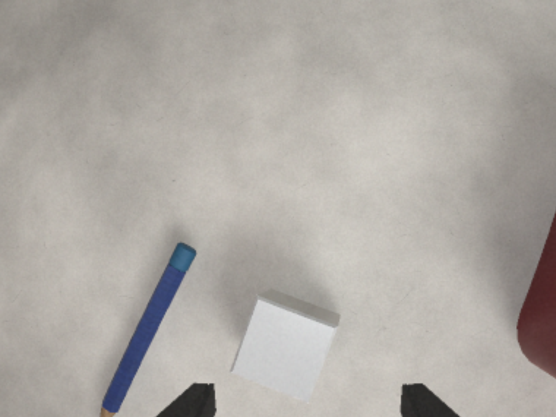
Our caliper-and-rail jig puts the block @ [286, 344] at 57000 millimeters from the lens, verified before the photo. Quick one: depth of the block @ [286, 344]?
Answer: Roughly 187 millimeters. The 57000 millimeters figure must have the wrong number or unit.
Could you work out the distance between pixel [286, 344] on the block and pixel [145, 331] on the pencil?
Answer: about 78 millimeters
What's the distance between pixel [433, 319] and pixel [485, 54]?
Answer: about 135 millimeters
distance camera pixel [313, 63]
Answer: about 231 millimeters
